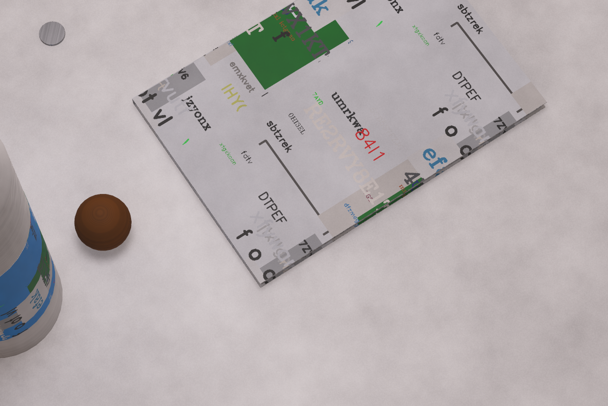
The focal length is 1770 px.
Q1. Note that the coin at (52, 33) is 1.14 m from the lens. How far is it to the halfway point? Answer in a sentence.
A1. It works out to 0.57 m.

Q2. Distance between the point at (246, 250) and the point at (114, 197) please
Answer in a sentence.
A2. It comes to 0.09 m.

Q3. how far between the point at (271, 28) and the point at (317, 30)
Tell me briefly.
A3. Straight line: 0.03 m.

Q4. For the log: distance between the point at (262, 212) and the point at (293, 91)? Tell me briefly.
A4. 0.08 m

